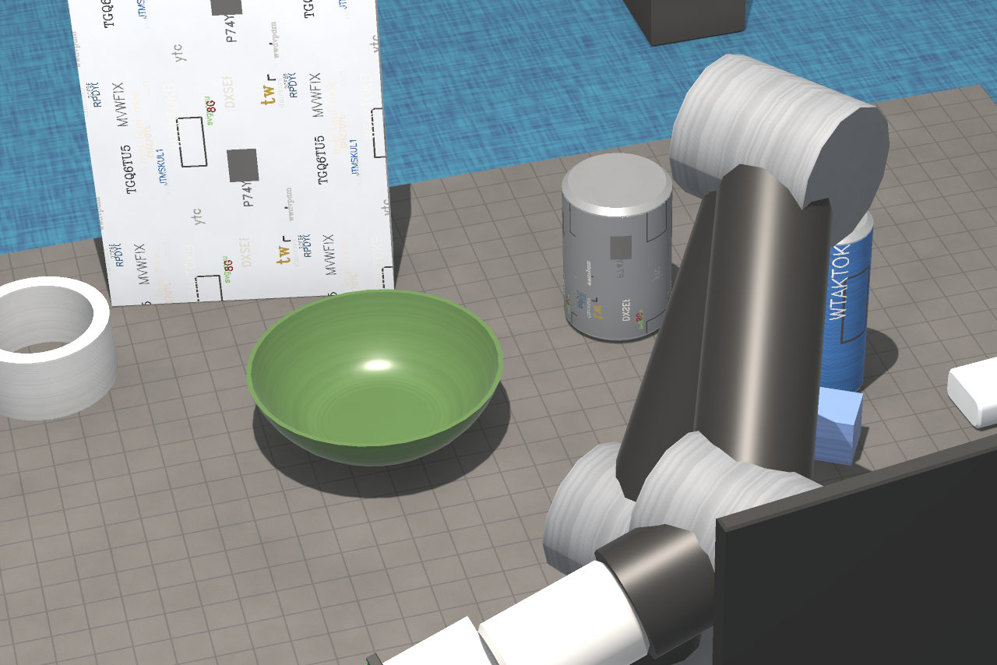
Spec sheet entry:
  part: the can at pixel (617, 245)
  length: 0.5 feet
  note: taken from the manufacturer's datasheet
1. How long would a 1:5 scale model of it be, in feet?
0.1 feet
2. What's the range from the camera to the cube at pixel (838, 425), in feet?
6.7 feet
